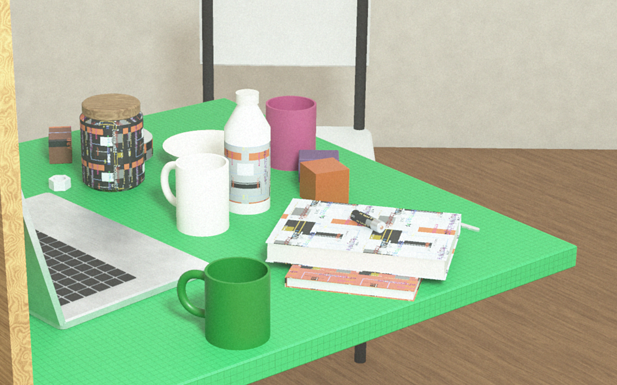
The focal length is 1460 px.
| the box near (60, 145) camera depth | 7 ft. |
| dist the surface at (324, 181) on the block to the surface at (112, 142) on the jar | 1 ft. |
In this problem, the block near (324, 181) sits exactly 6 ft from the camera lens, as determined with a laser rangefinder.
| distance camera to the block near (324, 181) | 6 ft. |
